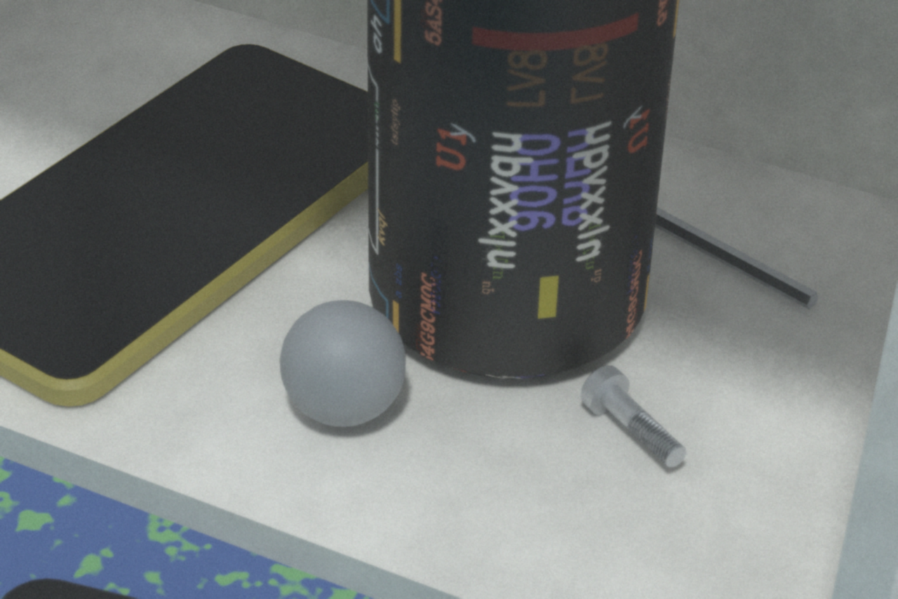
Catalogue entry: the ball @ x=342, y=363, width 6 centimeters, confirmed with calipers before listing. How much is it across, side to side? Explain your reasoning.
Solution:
Real span ≈ 6.0 cm (your figure)
Answer: 6.0 cm
